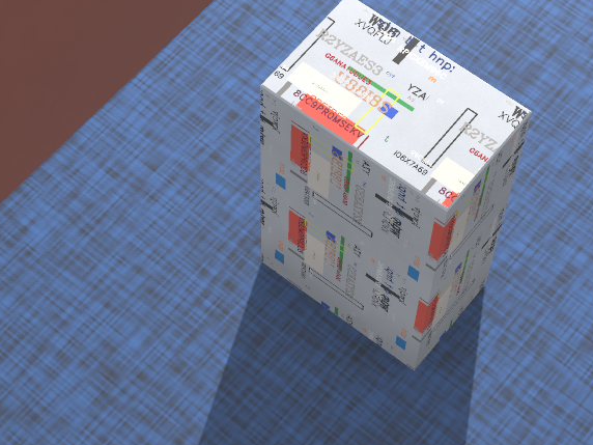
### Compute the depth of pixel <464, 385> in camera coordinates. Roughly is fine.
It's roughly 0.78 m from the lens.

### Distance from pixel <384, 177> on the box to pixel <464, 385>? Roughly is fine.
It comes to 0.17 m.

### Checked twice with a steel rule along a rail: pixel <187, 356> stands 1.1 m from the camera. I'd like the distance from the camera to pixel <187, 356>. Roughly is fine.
1.1 m.

